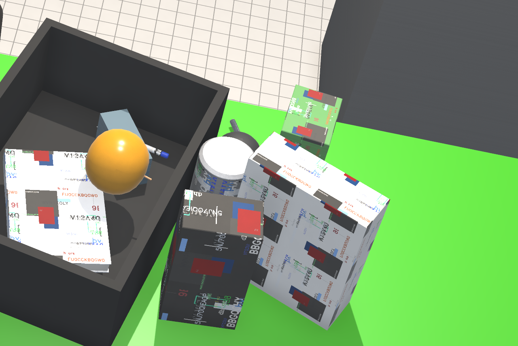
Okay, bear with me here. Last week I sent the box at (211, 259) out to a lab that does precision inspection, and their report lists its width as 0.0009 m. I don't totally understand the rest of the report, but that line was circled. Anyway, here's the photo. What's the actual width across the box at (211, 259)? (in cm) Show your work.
0.0009 m can't be right, so I'll go by the picture.
Depth ≈ 178.3 cm
Endpoints: (169, 249), (252, 270)
Apparent size = √((252 - 169)² + (270 - 249)²) = 86 px
Focal length ≈ 1520 px
Physical size = depth · apparent size / focal length = 178.3 · 86 / 1520 = 10.1 cm
